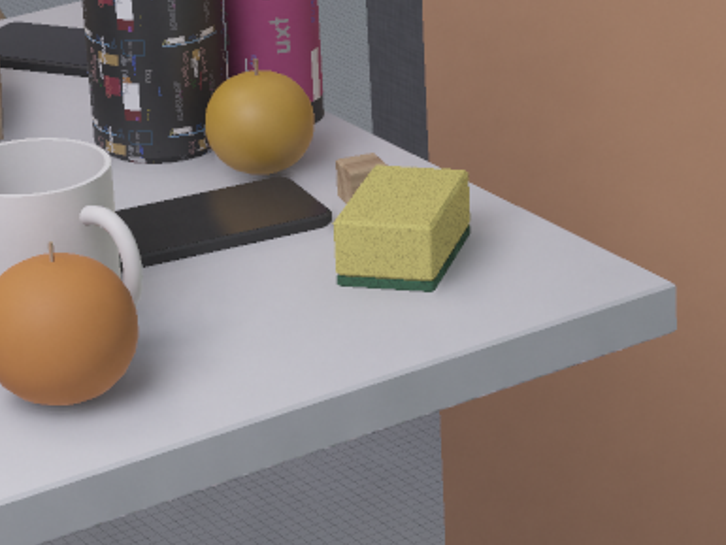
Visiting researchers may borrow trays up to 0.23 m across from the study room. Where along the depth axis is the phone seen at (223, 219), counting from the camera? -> 1.76 m
